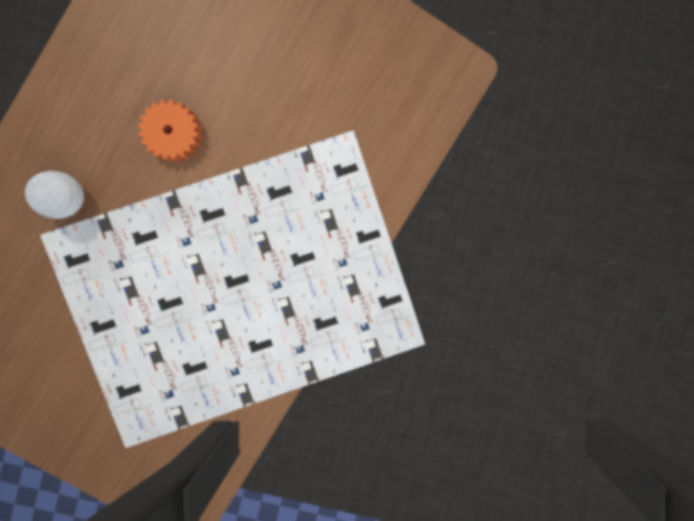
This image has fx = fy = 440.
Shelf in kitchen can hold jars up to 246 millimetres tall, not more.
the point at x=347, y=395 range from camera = 419 millimetres.
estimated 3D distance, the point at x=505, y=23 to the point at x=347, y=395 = 376 millimetres.
